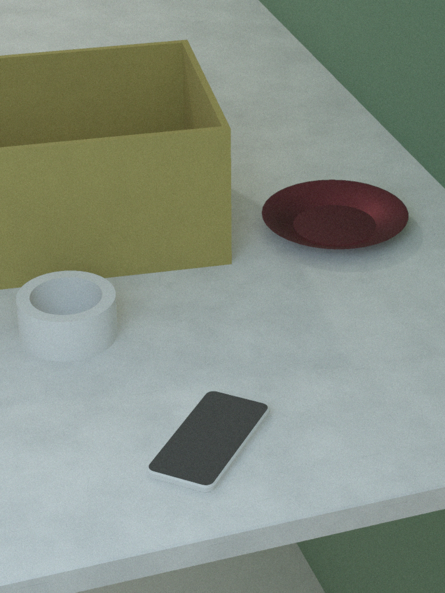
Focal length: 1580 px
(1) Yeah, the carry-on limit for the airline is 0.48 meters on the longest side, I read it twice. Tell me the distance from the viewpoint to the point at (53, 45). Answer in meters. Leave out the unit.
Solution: 2.36
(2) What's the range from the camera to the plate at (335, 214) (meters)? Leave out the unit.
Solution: 1.89
